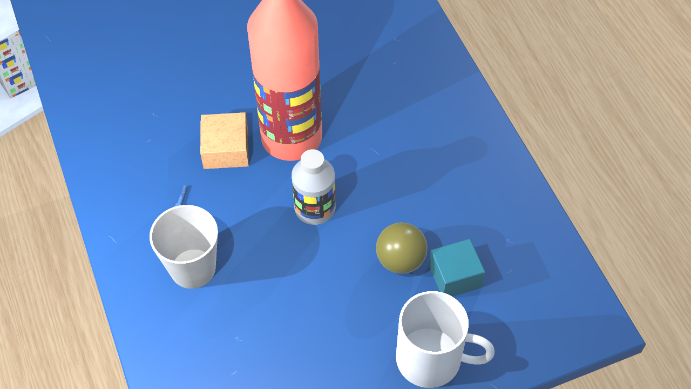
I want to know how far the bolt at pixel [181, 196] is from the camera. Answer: 1.42 meters
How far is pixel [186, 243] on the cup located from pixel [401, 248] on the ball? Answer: 0.29 meters
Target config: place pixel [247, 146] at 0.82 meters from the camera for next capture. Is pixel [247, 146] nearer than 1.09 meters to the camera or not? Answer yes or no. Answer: No
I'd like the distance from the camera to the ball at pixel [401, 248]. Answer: 1.31 meters
